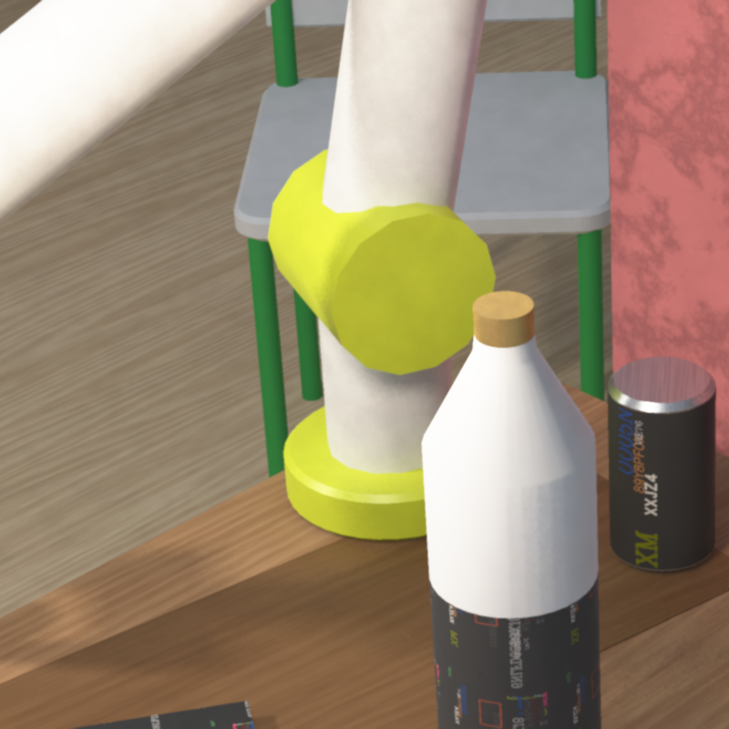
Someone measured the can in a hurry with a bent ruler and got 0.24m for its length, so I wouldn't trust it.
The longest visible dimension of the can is 0.13m.
